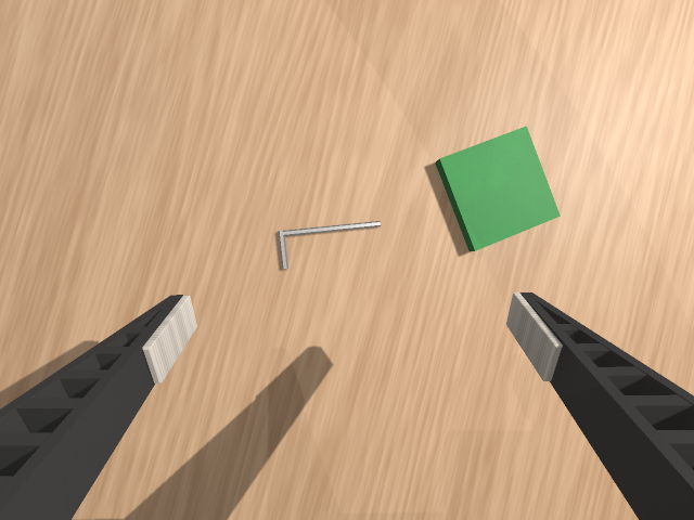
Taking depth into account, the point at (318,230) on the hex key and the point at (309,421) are 9.7cm apart.
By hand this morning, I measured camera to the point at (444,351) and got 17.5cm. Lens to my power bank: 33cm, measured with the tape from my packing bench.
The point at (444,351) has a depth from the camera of 17.5cm.
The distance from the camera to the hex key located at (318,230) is 16.7cm.
